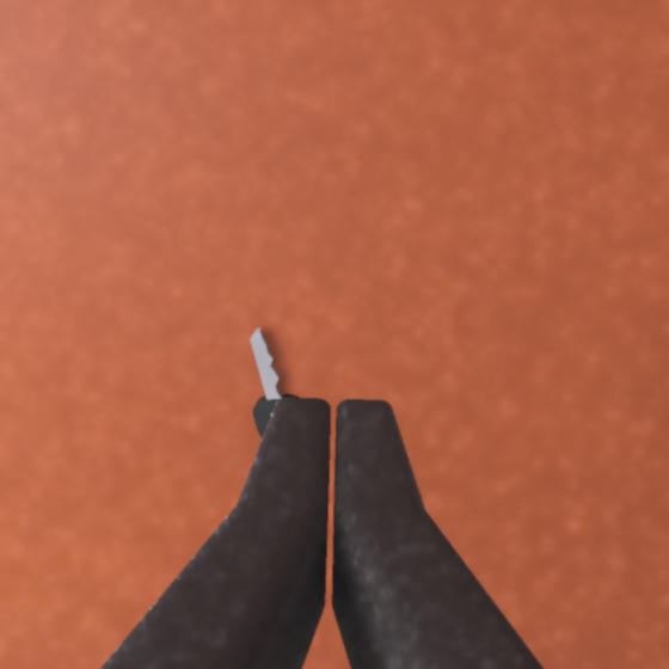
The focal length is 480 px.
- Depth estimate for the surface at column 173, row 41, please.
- 13.1 centimetres
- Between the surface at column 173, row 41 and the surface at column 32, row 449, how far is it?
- 17.8 centimetres
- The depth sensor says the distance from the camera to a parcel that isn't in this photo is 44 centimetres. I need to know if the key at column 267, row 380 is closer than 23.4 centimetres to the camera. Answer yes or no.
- Yes
